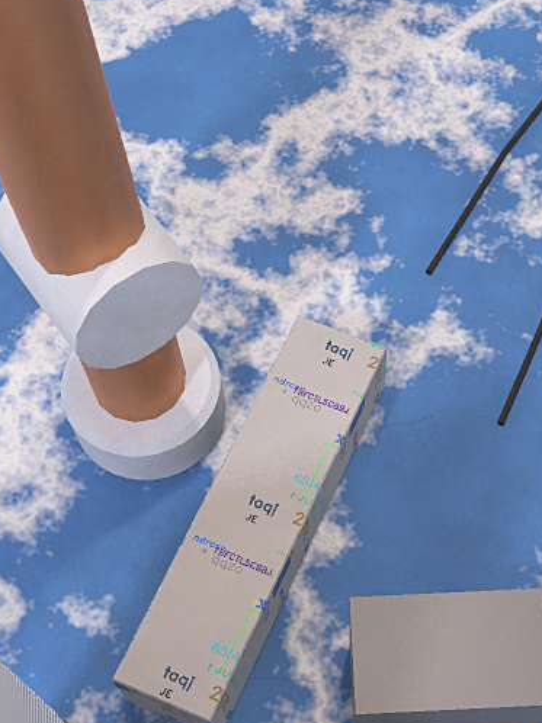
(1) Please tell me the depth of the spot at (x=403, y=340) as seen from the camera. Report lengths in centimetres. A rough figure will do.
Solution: roughly 60 centimetres
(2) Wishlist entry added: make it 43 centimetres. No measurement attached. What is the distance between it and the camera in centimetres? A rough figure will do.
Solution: roughly 60 centimetres
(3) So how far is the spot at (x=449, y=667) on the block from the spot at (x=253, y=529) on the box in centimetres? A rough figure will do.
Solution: roughly 11 centimetres
